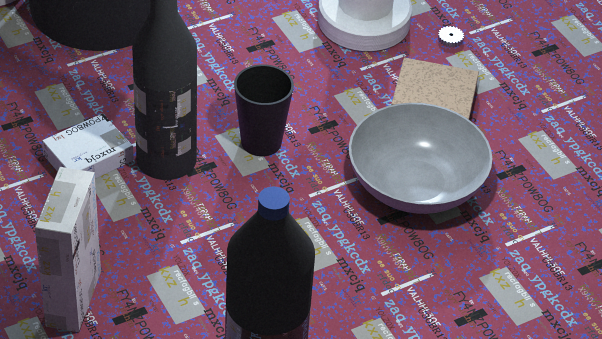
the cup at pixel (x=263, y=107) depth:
1.9 meters.
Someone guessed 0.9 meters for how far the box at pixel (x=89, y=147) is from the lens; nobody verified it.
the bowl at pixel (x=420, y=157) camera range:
2 meters.
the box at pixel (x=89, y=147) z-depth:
1.9 meters.
